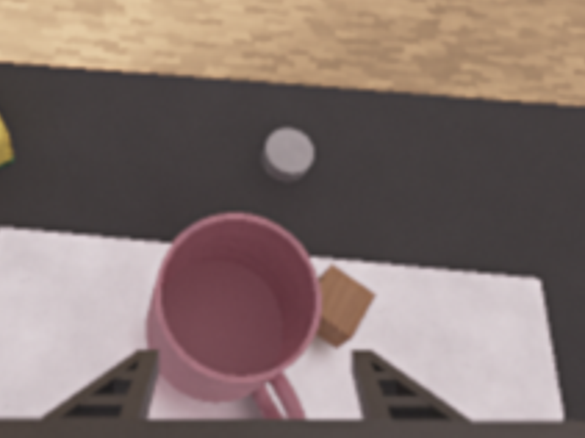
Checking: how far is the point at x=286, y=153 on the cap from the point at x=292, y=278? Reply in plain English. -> It's about 10.7 centimeters.
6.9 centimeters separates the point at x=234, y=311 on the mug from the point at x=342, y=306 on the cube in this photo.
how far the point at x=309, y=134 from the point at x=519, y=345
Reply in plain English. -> Straight line: 20.5 centimeters.
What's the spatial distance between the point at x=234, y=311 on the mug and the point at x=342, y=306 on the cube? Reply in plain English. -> No need to estimate: it's 6.9 centimeters.
